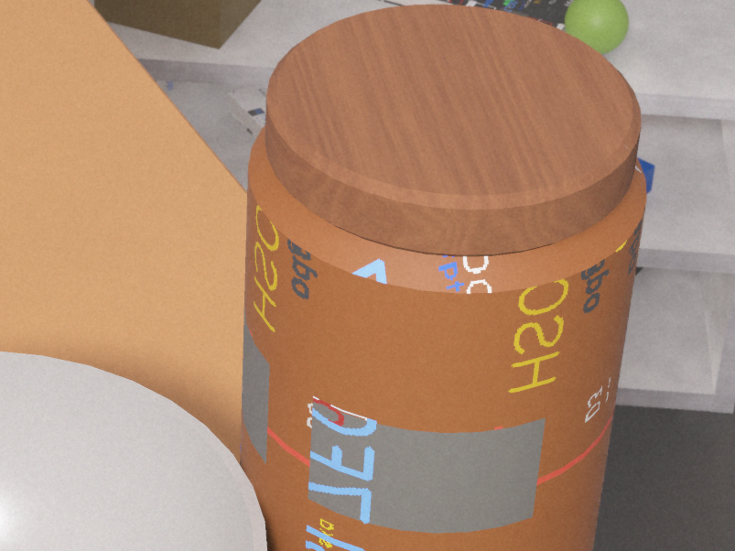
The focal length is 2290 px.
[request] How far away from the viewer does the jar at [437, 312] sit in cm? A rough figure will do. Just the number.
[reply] 46
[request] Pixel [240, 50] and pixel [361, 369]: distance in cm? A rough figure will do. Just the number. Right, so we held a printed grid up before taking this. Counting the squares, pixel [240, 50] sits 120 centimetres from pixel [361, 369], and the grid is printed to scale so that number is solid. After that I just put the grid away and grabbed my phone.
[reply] 120
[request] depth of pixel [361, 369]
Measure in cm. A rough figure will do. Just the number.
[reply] 47
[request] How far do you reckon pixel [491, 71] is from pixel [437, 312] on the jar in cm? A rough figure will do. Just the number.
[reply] 6
